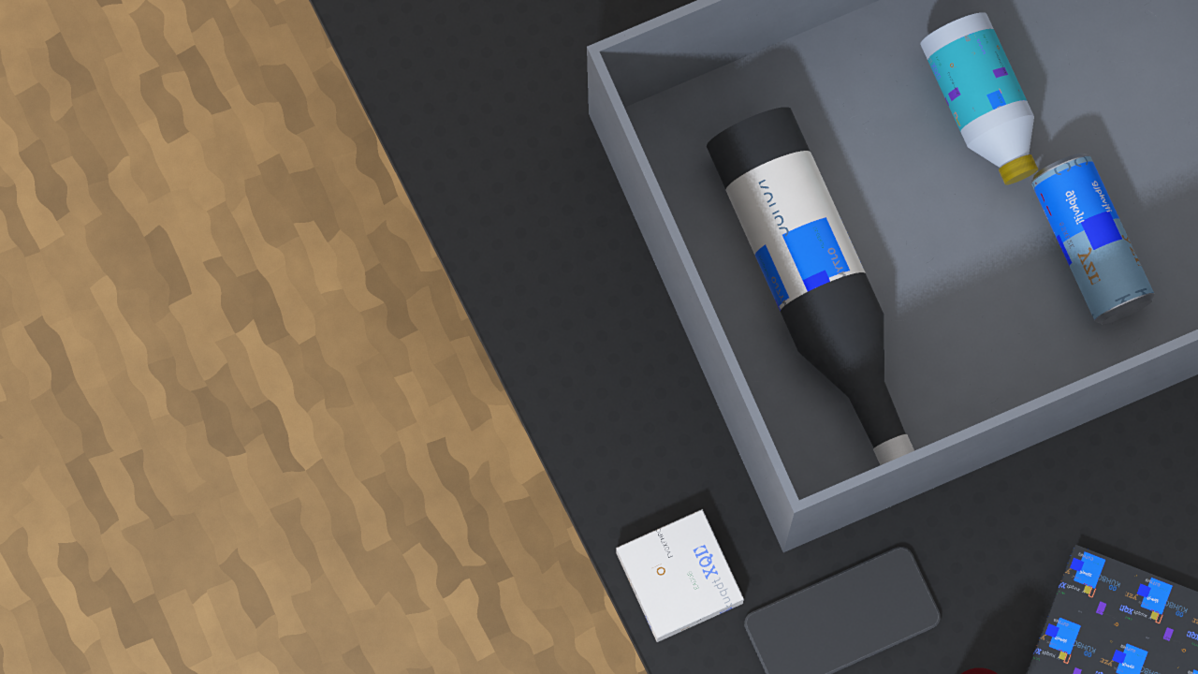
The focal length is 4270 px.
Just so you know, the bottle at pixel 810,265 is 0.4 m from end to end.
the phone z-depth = 4.61 m.
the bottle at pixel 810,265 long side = 0.4 m.
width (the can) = 0.07 m.
